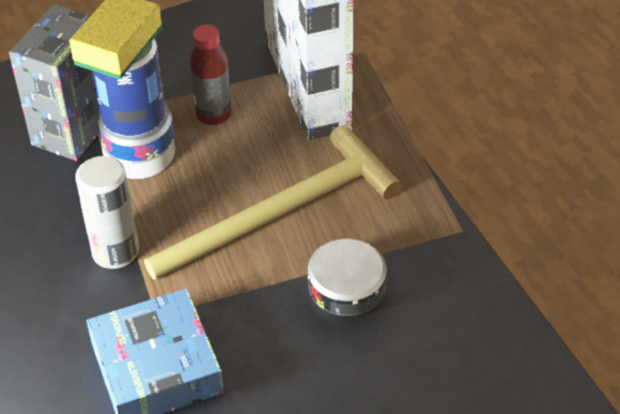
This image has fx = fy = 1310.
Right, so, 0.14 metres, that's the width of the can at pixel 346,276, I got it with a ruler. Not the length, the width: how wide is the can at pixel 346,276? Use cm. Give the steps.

Physical size = 14.0 cm (from the question)
So the width is 14.0 cm.
